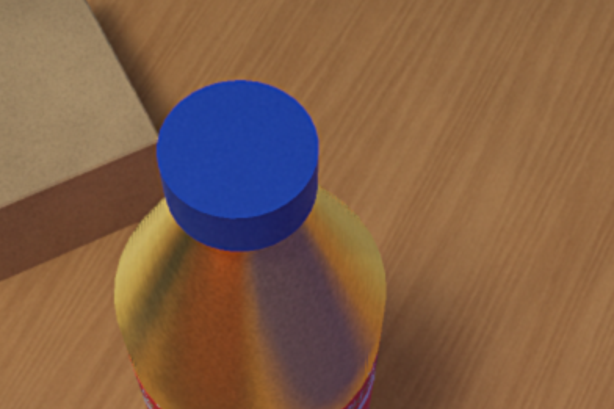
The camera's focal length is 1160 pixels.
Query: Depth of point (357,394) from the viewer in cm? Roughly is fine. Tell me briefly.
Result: Somewhere near 28 cm.
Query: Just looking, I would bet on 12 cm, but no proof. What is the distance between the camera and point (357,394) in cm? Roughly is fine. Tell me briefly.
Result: Around 28 cm.
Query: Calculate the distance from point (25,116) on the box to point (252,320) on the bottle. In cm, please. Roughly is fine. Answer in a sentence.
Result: It's about 19 cm.
